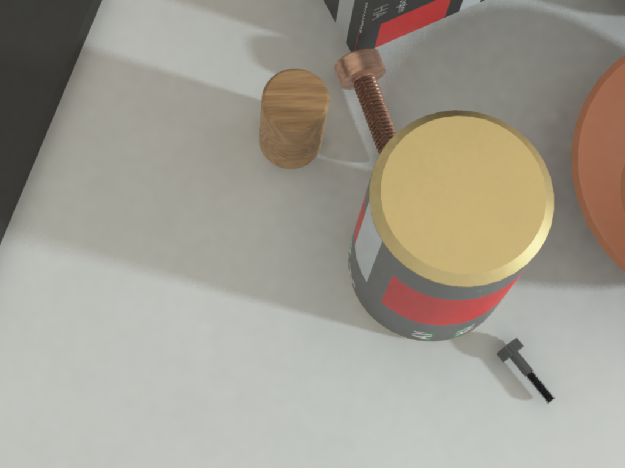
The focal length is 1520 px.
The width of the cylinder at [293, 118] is 1.1 inches.
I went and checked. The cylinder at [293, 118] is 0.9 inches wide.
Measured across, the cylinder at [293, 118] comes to 0.9 inches.
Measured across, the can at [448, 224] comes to 2.2 inches.
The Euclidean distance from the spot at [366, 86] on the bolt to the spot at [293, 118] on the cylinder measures 1.9 inches.
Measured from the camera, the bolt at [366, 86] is 22.2 inches away.
